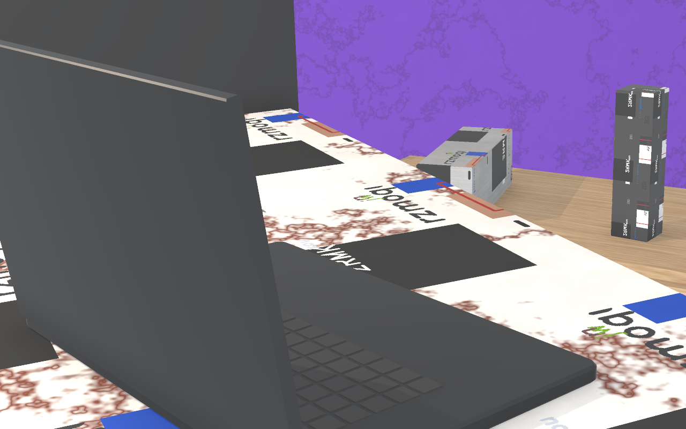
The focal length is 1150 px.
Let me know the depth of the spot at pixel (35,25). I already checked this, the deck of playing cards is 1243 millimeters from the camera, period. It's roughly 1418 millimeters from the lens.
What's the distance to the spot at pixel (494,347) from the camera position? Roughly 757 millimeters.
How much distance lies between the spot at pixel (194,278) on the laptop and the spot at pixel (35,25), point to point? roughly 914 millimeters
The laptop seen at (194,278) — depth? It's about 598 millimeters away.
